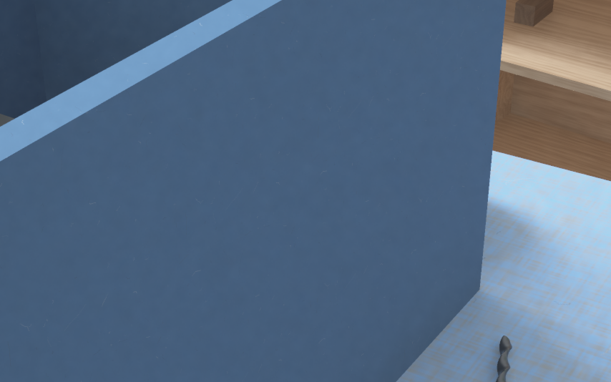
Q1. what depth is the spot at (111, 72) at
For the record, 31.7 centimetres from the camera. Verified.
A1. Depth: 31.7 centimetres.

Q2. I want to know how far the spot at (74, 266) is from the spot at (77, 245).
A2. I get 0.6 centimetres.

